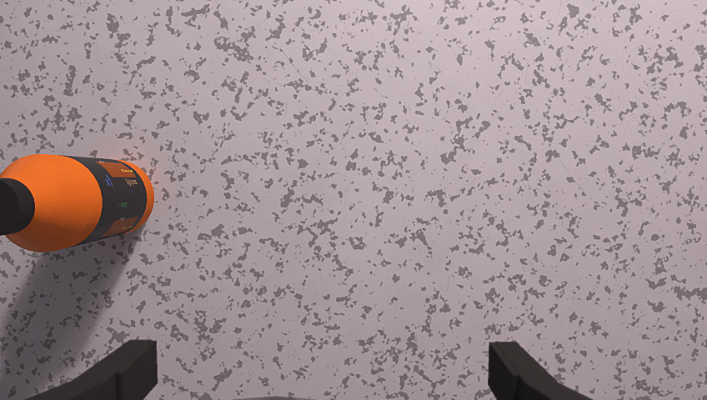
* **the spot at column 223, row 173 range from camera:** 41.1 cm
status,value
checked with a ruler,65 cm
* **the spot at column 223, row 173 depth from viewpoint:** 65 cm
